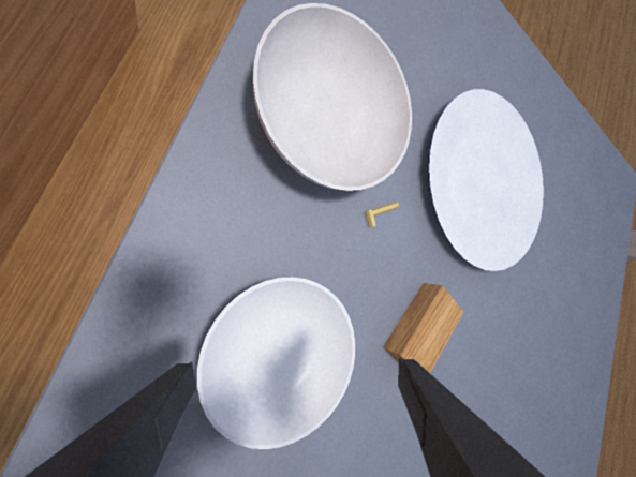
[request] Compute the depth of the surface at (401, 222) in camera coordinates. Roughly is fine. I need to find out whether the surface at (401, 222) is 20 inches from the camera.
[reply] Approximately 14 inches
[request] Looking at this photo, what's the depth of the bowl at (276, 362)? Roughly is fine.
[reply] Approximately 11 inches
